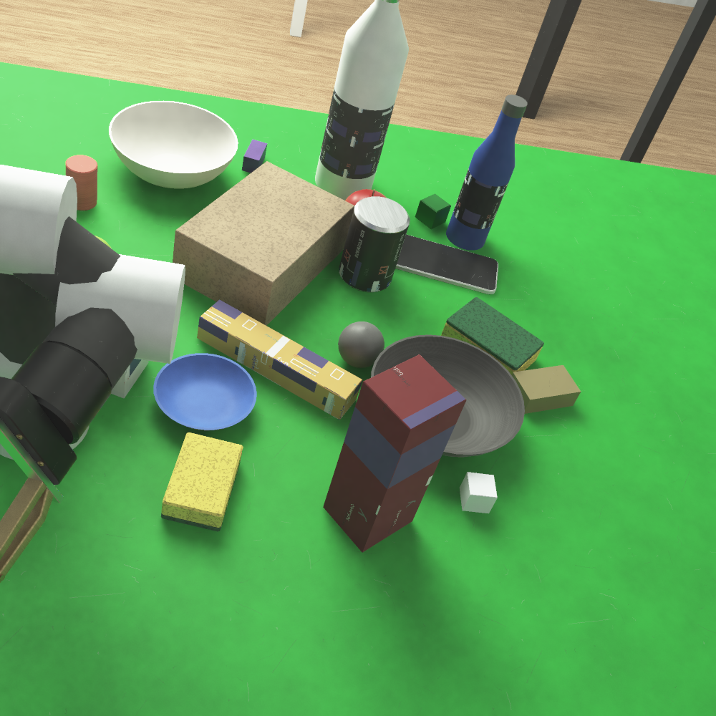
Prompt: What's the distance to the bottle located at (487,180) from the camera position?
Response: 49.4 inches

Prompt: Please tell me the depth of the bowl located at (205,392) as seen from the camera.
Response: 40.9 inches

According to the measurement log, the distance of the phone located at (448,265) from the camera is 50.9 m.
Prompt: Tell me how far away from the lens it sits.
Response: About 50.9 inches, going by the photo. Is 50.9 m a typo?

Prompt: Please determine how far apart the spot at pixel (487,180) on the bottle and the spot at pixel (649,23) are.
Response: 120.4 inches

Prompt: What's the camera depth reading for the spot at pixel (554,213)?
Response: 57.4 inches

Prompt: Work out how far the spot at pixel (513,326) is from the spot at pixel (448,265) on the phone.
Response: 6.1 inches

